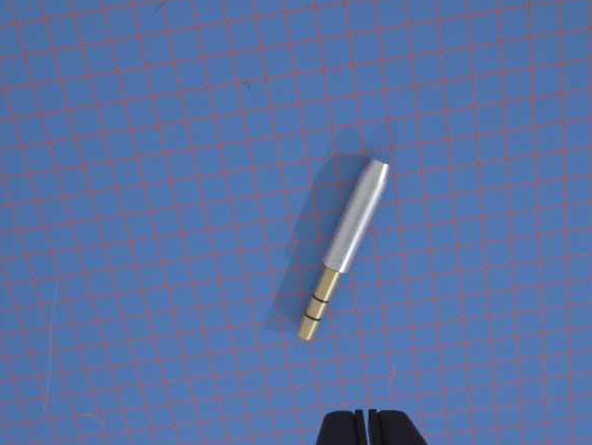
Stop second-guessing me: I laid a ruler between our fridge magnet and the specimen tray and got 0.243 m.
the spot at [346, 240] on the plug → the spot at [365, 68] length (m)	0.058
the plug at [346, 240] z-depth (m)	0.188
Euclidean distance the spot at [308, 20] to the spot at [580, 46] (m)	0.089
